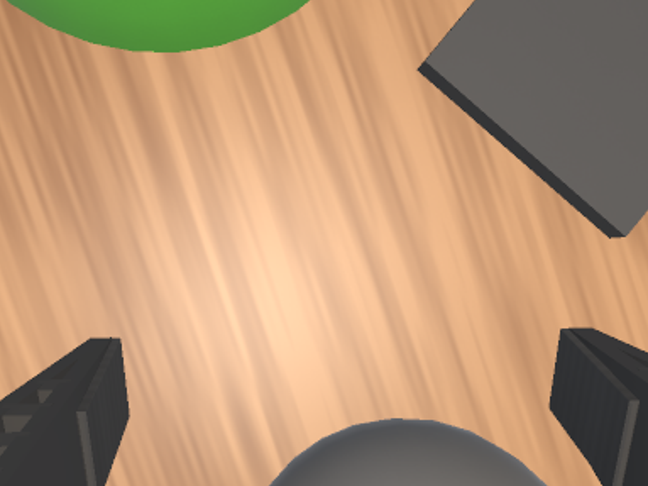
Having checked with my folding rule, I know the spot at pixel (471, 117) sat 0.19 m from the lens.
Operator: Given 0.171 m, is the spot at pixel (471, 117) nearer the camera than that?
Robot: no
